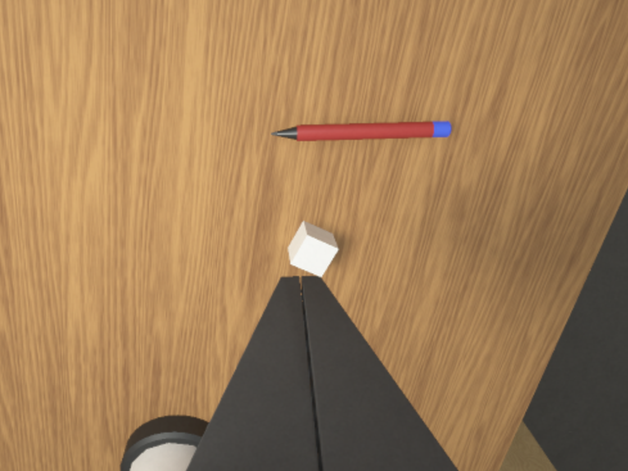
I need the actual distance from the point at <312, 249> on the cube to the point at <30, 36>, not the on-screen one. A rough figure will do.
8 inches
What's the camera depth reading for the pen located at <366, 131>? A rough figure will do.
11 inches
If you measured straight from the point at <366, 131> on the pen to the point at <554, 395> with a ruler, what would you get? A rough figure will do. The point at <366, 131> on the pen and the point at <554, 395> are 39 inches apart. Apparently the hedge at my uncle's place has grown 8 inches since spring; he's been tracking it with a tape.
39 inches
